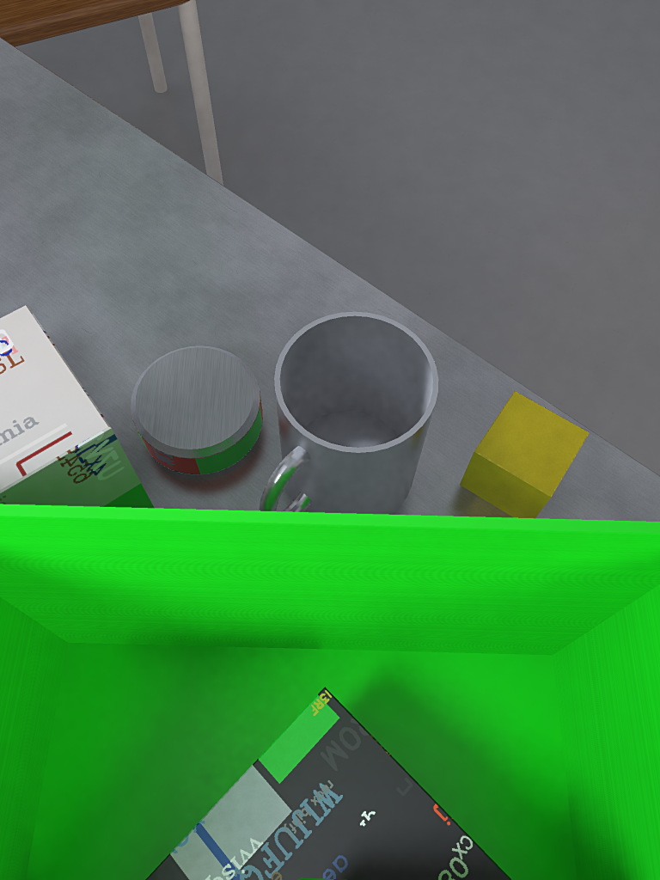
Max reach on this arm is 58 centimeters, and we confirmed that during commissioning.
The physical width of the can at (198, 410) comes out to 8.3 centimeters.
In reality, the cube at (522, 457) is 5.2 centimeters wide.
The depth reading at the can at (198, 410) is 48.1 centimeters.
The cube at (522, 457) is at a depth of 45 centimeters.
